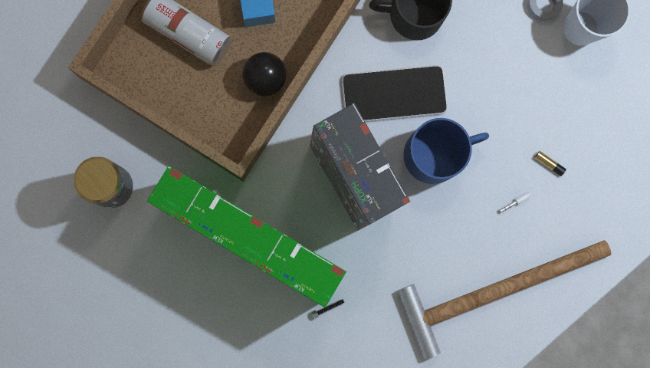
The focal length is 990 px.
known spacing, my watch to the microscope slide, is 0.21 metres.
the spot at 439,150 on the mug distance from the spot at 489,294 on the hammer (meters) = 0.23
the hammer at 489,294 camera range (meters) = 1.5
